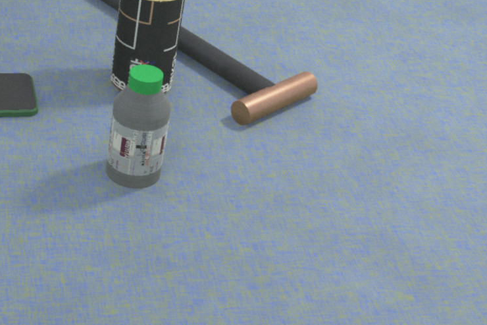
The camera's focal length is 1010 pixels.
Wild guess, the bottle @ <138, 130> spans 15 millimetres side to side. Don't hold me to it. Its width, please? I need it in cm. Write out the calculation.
Depth ≈ 90.9 cm
Endpoints: (111, 122), (167, 130)
Apparent size = √((167 − 111)² + (130 − 122)²) = 57 px
Physical size = depth × apparent size ÷ focal length = 90.9 × 57 ÷ 1010 = 5.1 cm
